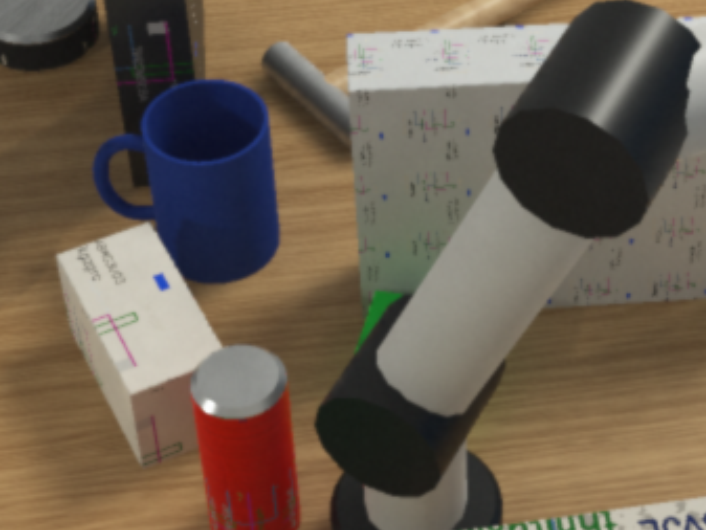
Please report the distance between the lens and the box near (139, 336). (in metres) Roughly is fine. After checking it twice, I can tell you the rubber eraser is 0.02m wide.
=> 1.3
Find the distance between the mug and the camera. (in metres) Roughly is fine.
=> 1.4
